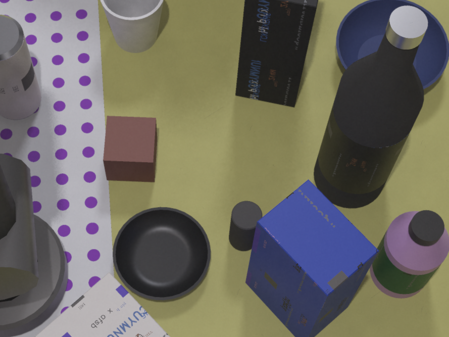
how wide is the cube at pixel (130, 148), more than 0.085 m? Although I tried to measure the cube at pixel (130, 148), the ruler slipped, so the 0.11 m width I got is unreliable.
No
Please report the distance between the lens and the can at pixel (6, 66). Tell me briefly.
Seen from the camera, the can at pixel (6, 66) lies at a depth of 0.944 m.
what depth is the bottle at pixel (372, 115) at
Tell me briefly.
Relative to the camera, the bottle at pixel (372, 115) sits at a depth of 0.835 m.
